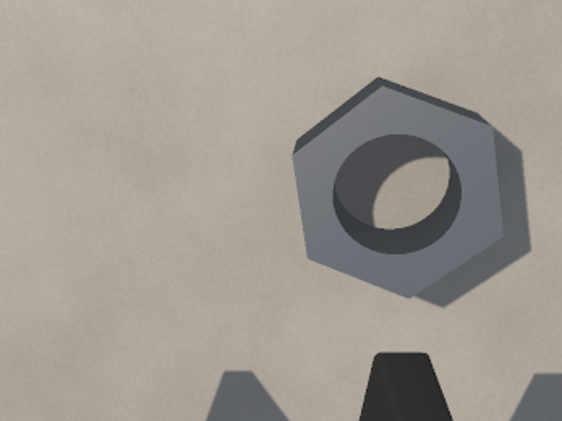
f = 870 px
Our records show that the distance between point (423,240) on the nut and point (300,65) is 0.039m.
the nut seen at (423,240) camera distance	0.159m
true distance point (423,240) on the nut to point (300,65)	0.039m
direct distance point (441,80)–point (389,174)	0.019m
